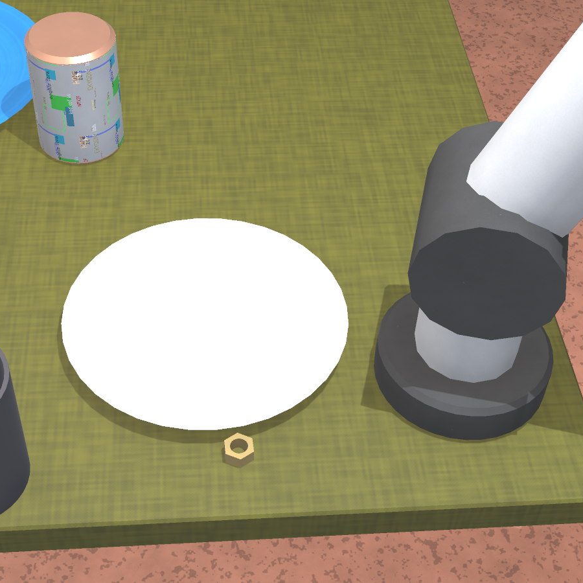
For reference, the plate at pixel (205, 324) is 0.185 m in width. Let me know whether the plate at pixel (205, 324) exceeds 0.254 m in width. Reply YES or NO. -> NO.
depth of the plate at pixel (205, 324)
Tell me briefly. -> That's 0.732 m.
